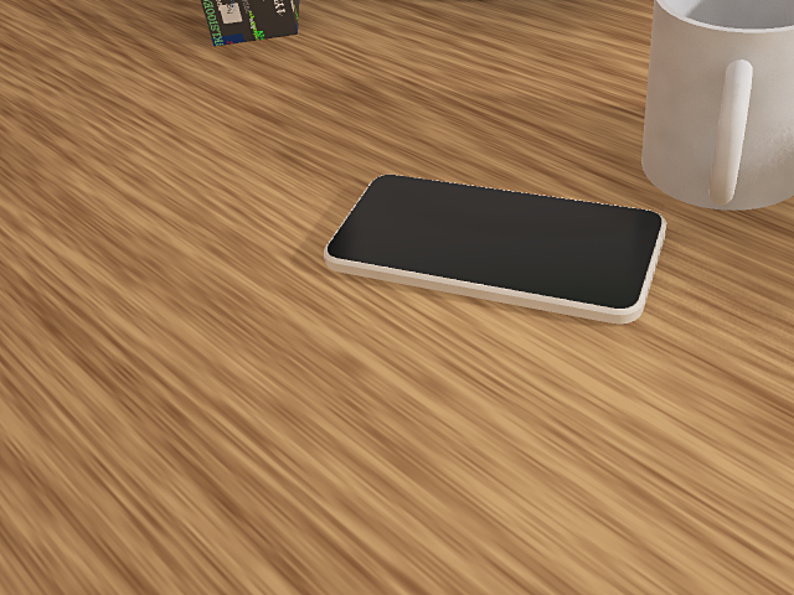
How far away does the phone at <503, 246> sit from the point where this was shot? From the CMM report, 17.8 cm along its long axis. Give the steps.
Real span ≈ 17.8 cm, as given
Edges: (348, 213), (654, 271)
Span in pixels = sqrt((654 - 348)^2 + (271 - 213)^2) = 311 px
Focal length ≈ 870 px
Distance from the camera = focal length * real span / span in pixels = 870 * 17.8 / 311 = 49.8 cm
